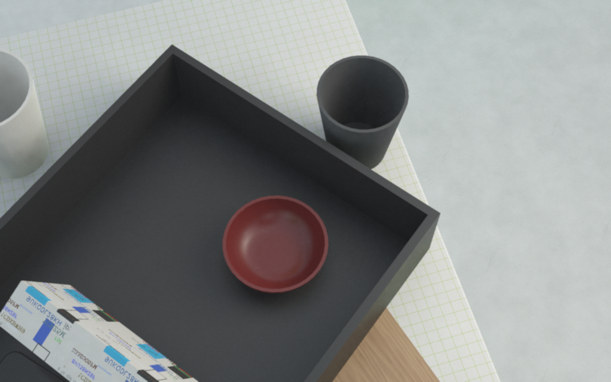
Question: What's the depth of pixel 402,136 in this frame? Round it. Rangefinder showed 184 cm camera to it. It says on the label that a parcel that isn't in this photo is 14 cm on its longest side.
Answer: 184 cm

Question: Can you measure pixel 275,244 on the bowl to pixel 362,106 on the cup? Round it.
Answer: around 16 cm

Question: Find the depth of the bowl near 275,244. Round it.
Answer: around 83 cm

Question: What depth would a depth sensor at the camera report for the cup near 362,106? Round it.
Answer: around 87 cm

